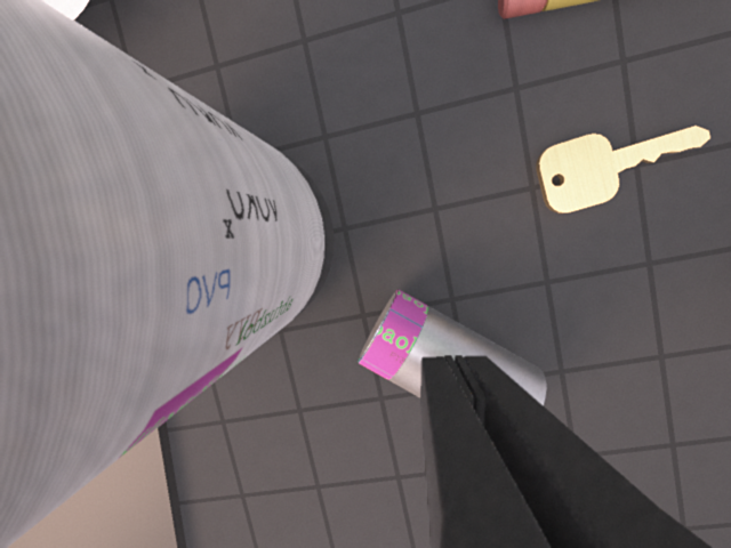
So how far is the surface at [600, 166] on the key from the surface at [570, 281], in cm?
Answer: Roughly 3.6 cm in a straight line.
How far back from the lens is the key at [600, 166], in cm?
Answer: Around 10.6 cm.
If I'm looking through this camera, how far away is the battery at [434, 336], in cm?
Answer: 9.8 cm, roughly.
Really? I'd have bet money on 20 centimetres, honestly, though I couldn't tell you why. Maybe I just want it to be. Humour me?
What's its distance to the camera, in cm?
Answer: Its depth is about 9.8 cm.
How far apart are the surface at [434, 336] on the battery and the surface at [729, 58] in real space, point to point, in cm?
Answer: Straight line: 11.9 cm.
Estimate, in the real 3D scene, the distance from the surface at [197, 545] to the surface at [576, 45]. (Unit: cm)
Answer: Just about 22.7 cm.
